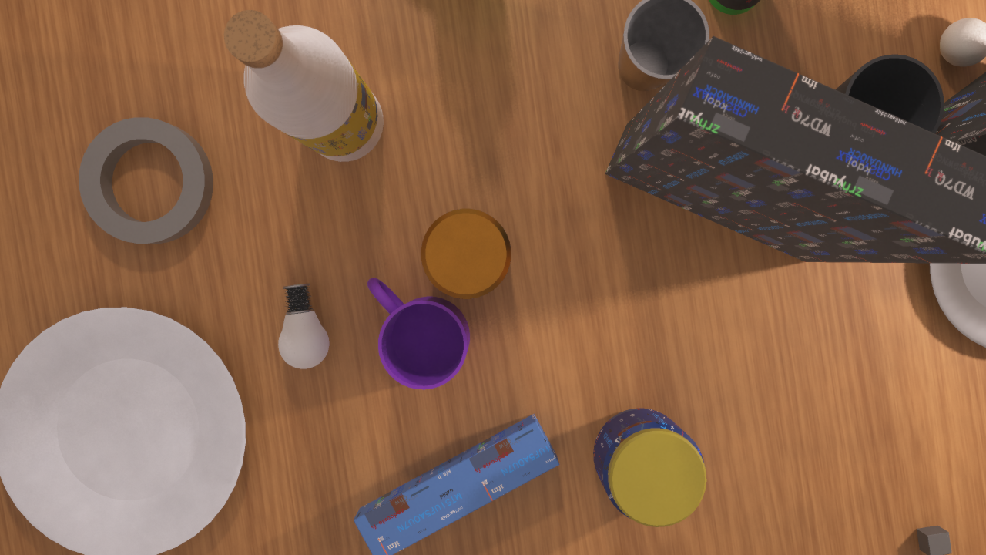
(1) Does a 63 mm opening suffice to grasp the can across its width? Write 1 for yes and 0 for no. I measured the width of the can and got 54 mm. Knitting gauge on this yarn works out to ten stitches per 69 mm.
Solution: 1
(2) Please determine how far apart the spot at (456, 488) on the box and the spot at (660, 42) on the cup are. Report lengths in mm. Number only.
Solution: 334
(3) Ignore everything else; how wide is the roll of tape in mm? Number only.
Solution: 90
